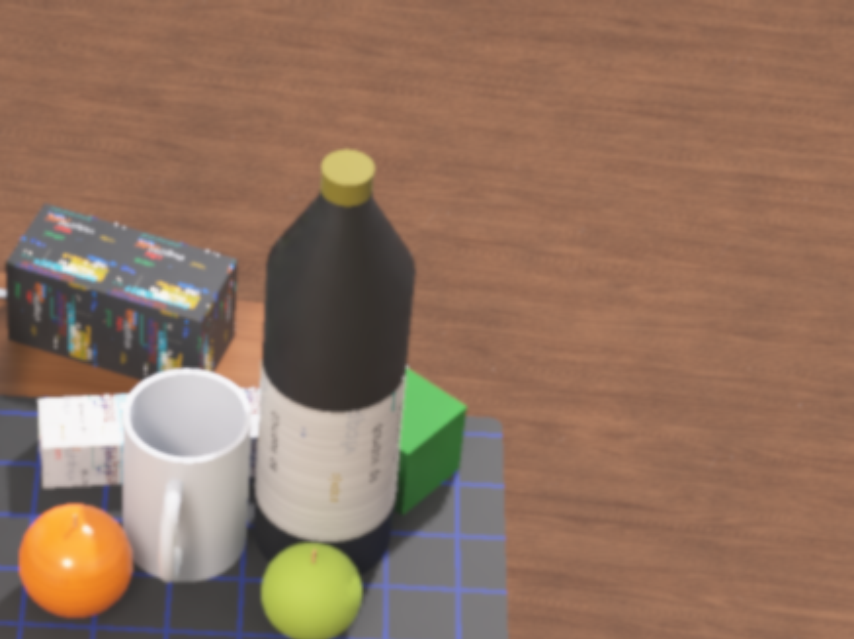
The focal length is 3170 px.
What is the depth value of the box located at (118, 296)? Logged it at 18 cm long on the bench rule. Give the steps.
Real size = 18.0 cm (as stated)
Endpoints: (7, 266), (234, 333)
Apparent size = √((234 - 7)² + (333 - 266)²) = 237 px
Distance from the camera = focal length × real size / apparent size = 3170 × 18.0 / 237 = 240.8 cm
